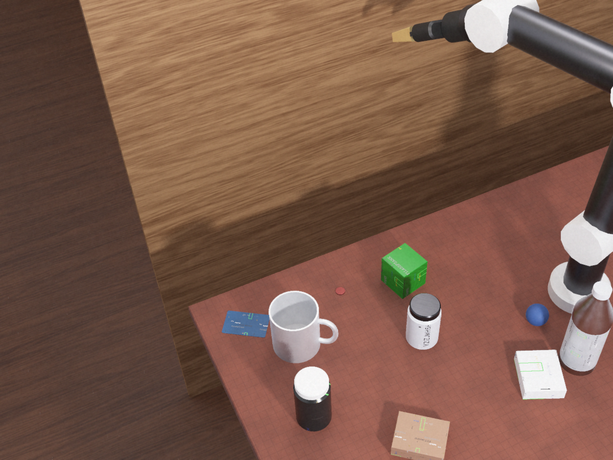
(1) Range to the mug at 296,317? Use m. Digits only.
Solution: 1.57
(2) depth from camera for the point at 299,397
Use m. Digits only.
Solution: 1.36
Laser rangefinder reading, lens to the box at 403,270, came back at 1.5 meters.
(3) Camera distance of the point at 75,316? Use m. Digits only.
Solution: 2.49
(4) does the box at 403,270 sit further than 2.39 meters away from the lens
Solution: Nope.
